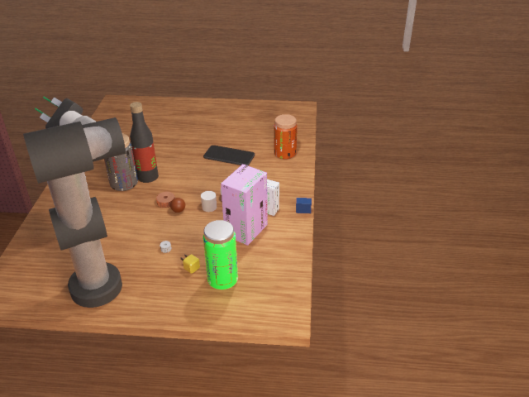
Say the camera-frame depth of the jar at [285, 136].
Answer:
About 162cm.
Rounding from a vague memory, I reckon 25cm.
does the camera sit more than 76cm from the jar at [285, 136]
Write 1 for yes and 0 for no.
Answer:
1
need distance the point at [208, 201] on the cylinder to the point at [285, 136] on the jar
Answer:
About 32cm.
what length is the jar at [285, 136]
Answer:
About 13cm.
